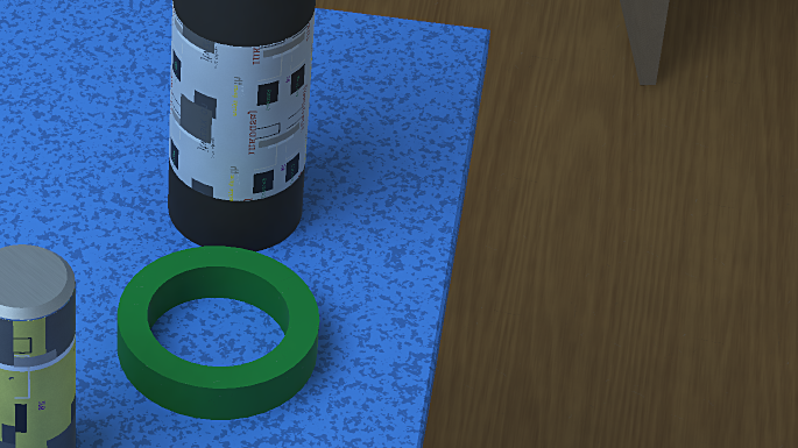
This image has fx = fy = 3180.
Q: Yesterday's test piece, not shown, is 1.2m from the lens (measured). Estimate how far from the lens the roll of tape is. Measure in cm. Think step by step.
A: True span: about 10.6 cm
Endpoints: (118, 332), (318, 332)
Span in the image = 318 - 118 = 200 px
Distance from the camera = focal length * true span / span in the image = 3180 * 10.6 / 200 = 168.5 cm
